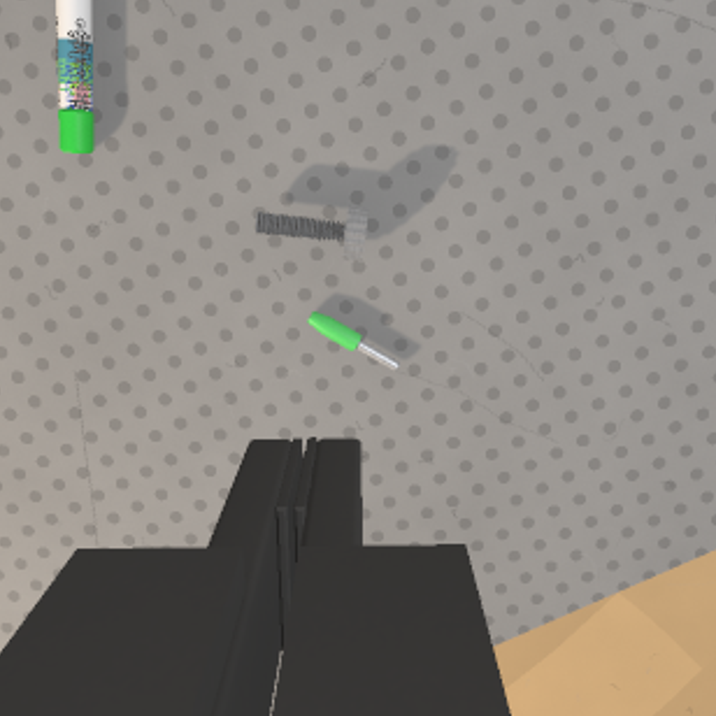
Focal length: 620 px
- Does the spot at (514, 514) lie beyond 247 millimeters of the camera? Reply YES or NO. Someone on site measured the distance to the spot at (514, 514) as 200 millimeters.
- NO
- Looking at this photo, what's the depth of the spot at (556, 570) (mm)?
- roughly 206 millimeters
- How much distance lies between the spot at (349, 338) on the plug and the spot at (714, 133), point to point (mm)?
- roughly 114 millimeters
